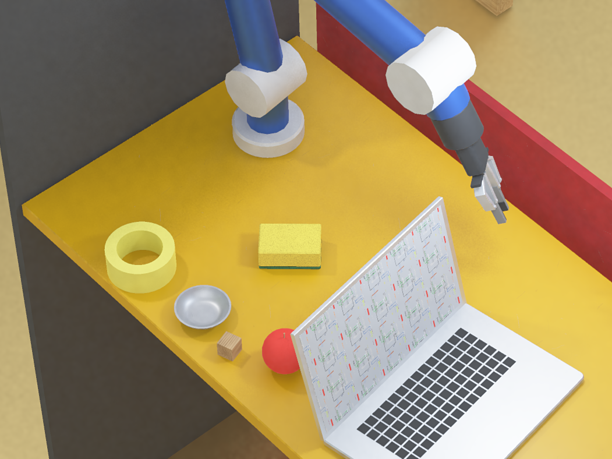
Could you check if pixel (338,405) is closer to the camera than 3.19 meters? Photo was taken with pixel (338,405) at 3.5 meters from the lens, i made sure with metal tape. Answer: no
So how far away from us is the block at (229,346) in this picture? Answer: 3.6 meters.
